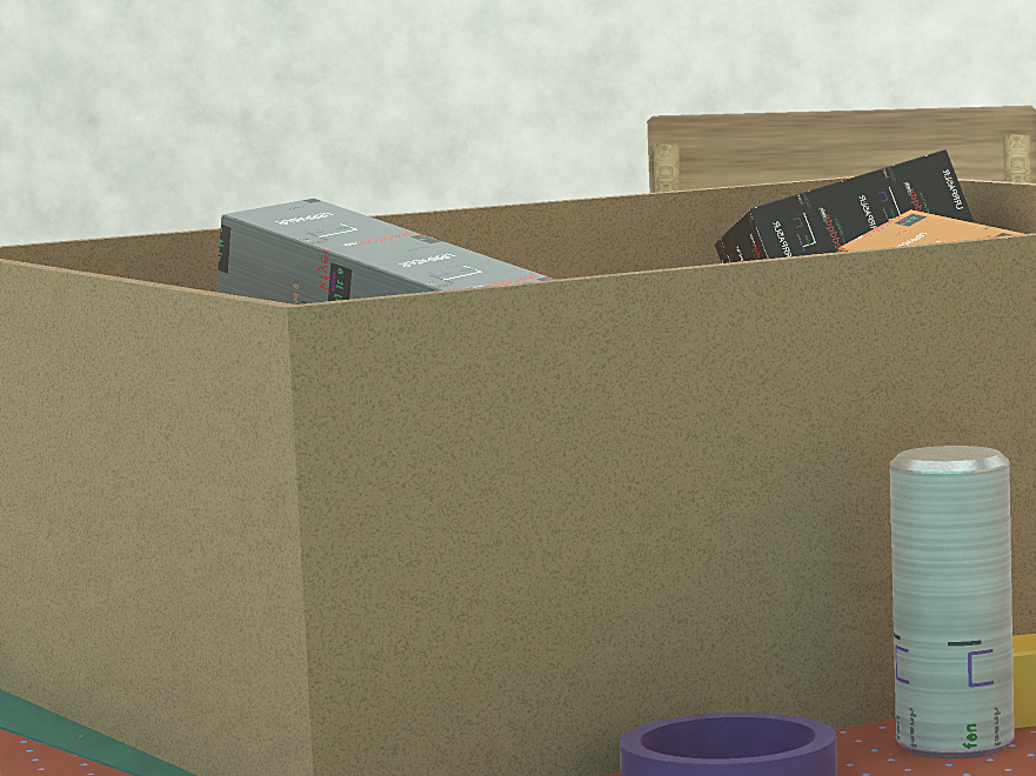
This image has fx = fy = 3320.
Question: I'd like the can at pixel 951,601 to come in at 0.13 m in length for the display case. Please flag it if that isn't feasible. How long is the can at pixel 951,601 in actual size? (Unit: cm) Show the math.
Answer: Distance ~ 147.0 cm
Opposite edges: (949, 446), (954, 758)
Size in the image = sqrt((954 - 949)**2 + (758 - 446)**2) = 312 px
True size = distance * size in the image / focal length = 147.0 * 312 / 3320 = 13.8 cm
